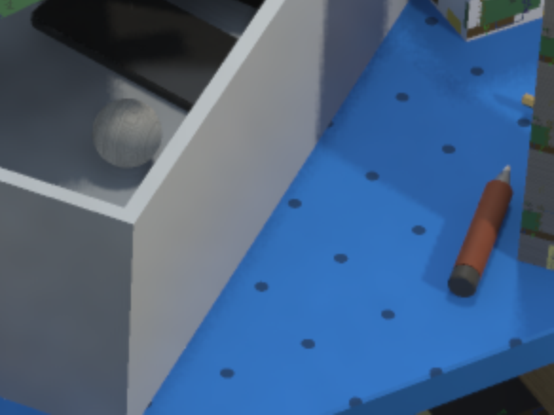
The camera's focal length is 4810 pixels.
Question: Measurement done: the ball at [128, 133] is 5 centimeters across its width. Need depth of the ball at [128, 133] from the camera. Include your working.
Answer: Real span ~ 5.0 cm (from the question)
Edges: (93, 133), (160, 133)
Span in pixels = 160 - 93 = 67 px
Distance = focal length * real span / span in pixels = 4810 * 5.0 / 67 = 359.0 cm
